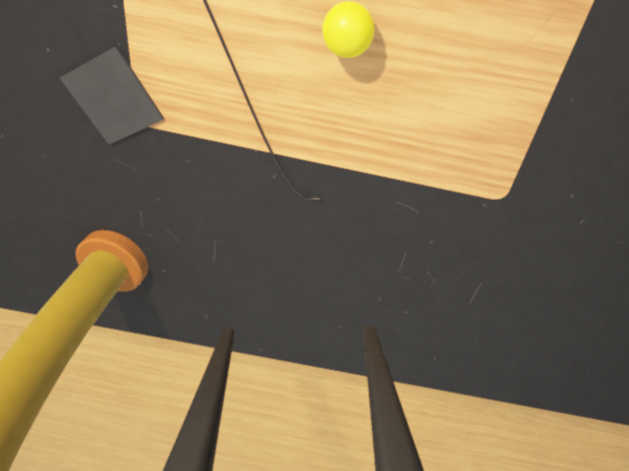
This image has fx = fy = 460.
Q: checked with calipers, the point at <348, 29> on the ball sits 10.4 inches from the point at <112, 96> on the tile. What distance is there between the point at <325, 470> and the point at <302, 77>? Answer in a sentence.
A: The distance from the point at <325, 470> to the point at <302, 77> is 99.7 inches.
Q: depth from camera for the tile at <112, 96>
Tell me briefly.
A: The tile at <112, 96> sits 19.1 inches from the camera.
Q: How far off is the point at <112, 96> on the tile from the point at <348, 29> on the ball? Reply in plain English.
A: Straight-line distance, the point at <348, 29> on the ball to the point at <112, 96> on the tile: 10.4 inches.
